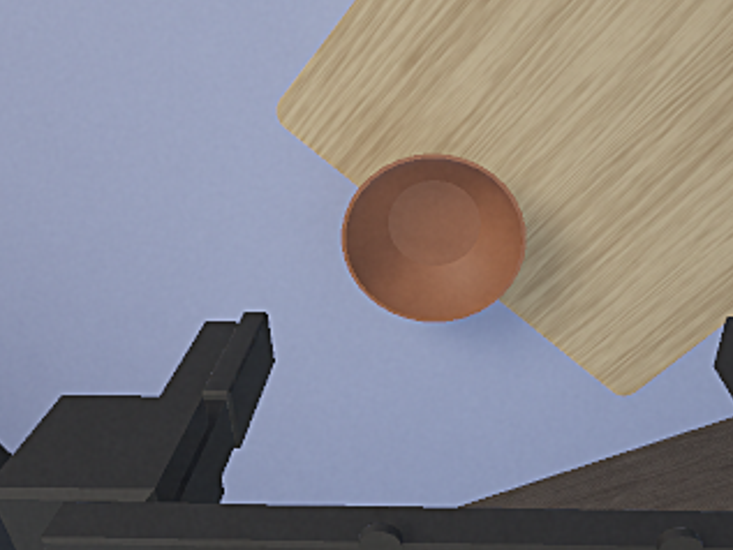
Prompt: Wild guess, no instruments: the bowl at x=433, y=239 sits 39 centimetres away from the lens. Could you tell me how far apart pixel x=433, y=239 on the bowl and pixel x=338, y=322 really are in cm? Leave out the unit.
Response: 11.2

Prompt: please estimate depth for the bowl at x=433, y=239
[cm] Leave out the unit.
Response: 47.7

